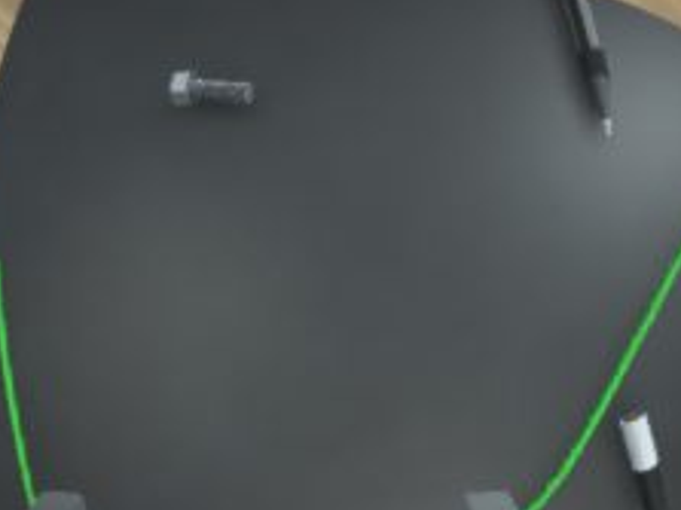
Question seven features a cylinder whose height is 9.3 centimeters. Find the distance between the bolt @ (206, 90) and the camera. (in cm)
17.8 cm.

